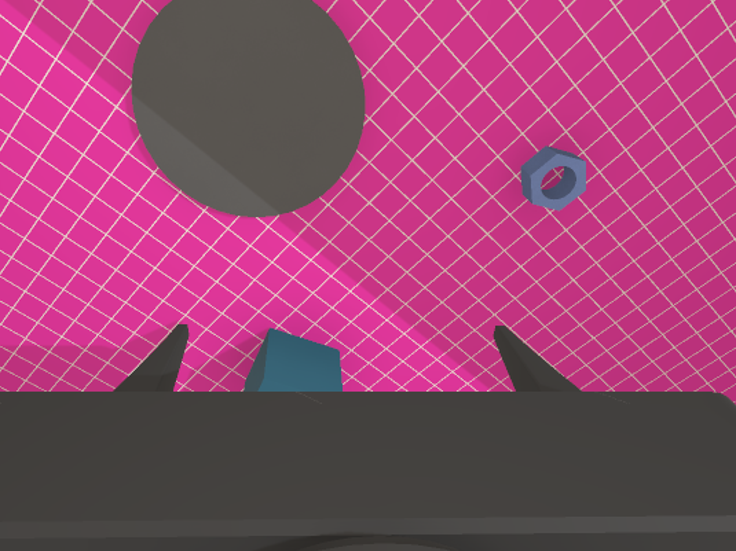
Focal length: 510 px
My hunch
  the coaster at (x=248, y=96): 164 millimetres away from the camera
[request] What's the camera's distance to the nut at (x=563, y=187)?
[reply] That's 260 millimetres.
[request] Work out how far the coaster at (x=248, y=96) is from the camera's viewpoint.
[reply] I'd say 224 millimetres.
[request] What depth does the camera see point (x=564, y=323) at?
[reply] It's about 311 millimetres away.
